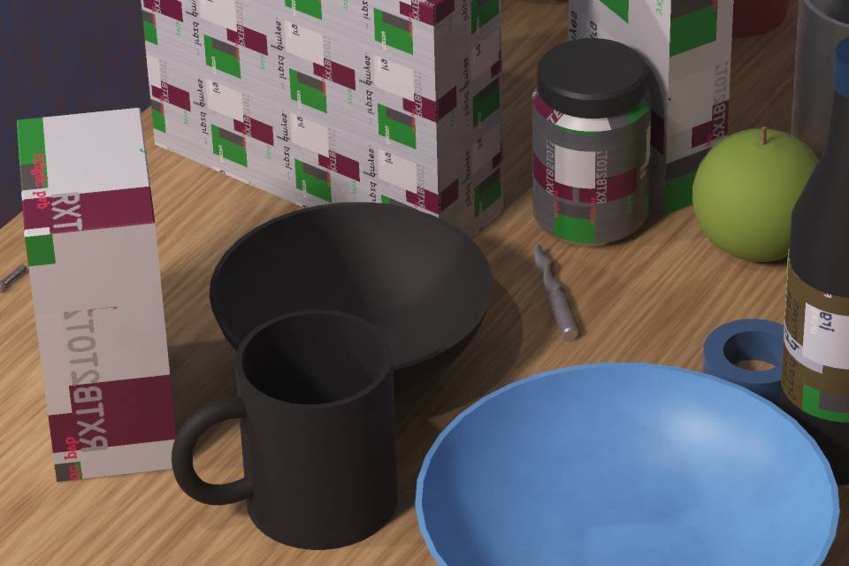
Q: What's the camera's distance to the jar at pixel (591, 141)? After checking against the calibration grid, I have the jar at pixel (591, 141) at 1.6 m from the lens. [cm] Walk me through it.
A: Depth = 160.0 cm (as stated)
No estimate is needed, so the answer is 160.0 cm.
